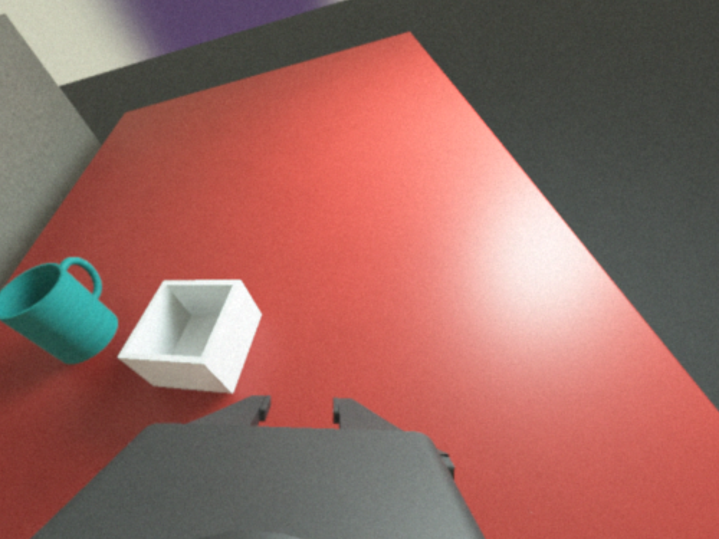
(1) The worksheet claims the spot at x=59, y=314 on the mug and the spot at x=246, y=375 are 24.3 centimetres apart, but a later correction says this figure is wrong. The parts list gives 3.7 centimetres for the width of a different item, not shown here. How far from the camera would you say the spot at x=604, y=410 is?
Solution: It's roughly 30.3 centimetres from the lens.
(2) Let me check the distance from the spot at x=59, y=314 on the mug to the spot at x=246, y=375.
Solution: It comes to 21.6 centimetres.
